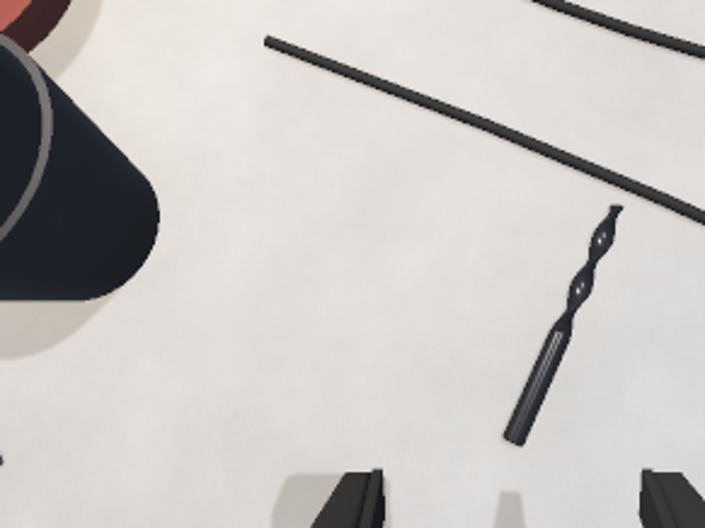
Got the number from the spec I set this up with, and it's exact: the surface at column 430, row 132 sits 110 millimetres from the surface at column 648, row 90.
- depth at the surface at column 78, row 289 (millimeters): 326
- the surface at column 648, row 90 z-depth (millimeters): 306
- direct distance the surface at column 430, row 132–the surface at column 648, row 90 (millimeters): 110
